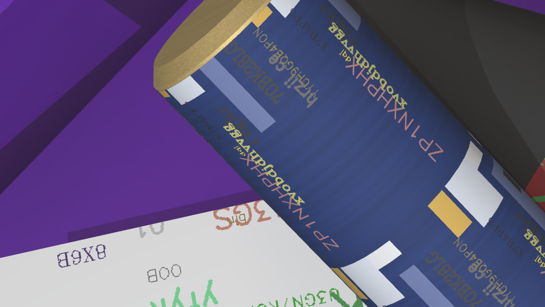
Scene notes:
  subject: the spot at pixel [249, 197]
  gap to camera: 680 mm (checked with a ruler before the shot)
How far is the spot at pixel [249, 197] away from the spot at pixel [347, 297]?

Straight line: 88 mm.

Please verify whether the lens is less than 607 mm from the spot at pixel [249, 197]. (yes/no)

No

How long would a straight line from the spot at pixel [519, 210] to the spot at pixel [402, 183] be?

33 mm

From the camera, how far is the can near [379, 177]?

The camera is 542 mm from the can near [379, 177].

